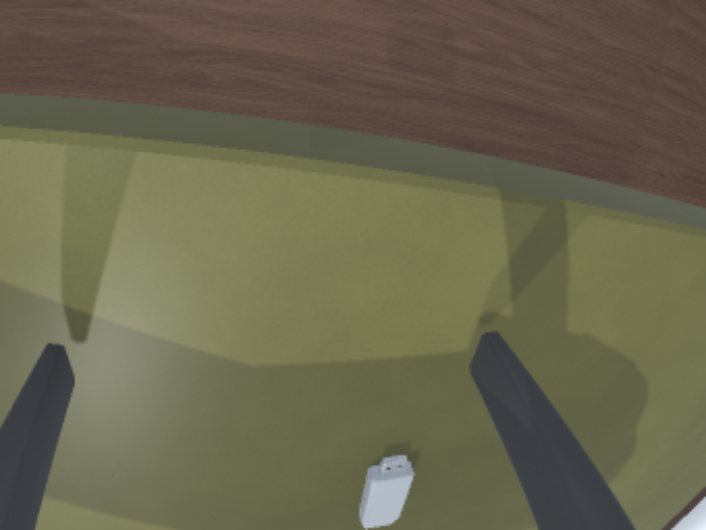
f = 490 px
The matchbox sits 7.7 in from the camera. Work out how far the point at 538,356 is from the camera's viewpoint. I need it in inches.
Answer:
Depth: 5.5 in.
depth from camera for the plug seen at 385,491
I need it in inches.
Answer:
It's about 5.9 in away.
